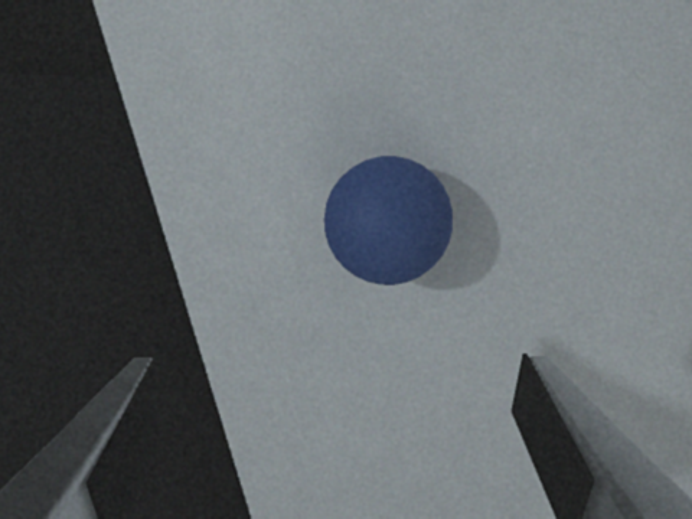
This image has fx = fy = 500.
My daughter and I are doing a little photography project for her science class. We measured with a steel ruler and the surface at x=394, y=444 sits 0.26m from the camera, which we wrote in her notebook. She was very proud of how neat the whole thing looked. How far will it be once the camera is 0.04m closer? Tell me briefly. It works out to 0.22m.
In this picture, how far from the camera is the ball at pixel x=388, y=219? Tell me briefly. The depth of the ball at pixel x=388, y=219 is 0.17m.
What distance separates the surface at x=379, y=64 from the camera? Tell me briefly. The camera is separated from the surface at x=379, y=64 by 0.201m.
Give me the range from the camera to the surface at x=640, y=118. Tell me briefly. The surface at x=640, y=118 sits 0.188m from the camera.
